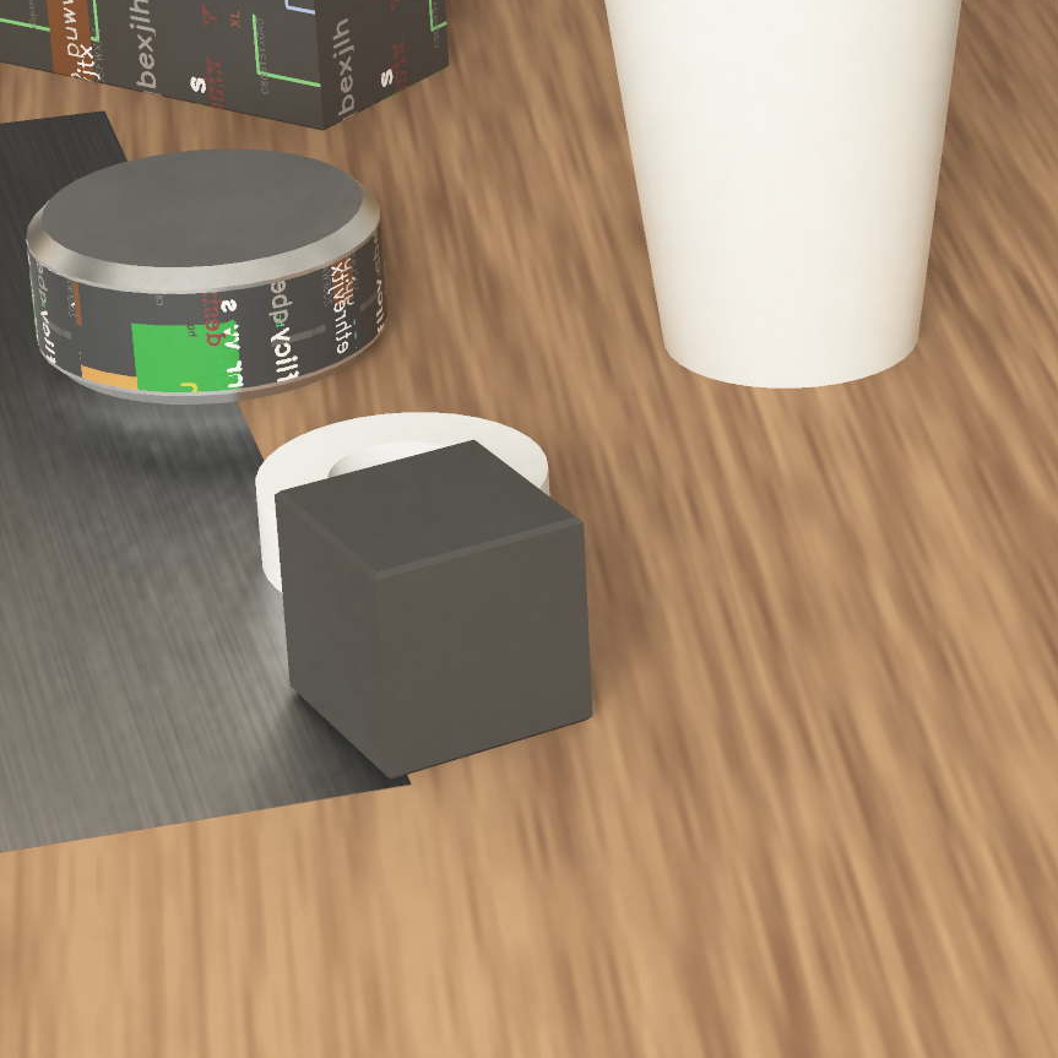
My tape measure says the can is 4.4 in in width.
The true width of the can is 4.4 in.
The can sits 50.8 in from the camera.
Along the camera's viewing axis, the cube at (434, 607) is 42.4 in out.
